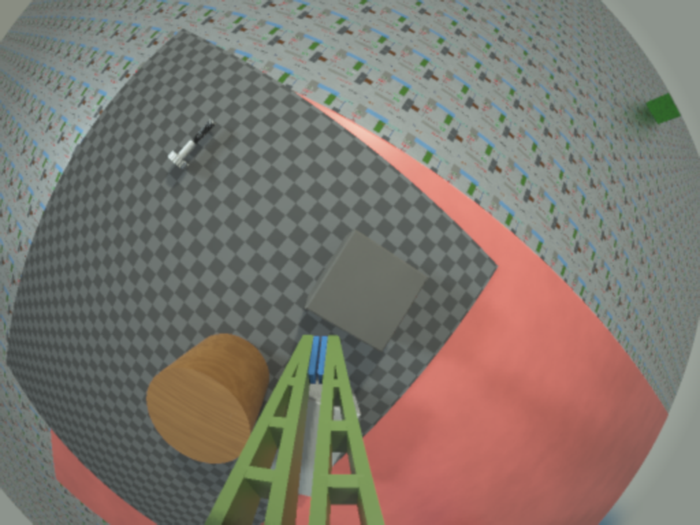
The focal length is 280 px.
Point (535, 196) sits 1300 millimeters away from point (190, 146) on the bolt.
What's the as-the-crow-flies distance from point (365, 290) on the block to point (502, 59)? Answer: around 1598 millimeters
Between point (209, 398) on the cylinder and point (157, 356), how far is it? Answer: around 100 millimeters
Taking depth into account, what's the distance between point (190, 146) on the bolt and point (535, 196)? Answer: 1300 millimeters
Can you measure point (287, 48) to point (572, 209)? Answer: around 1527 millimeters
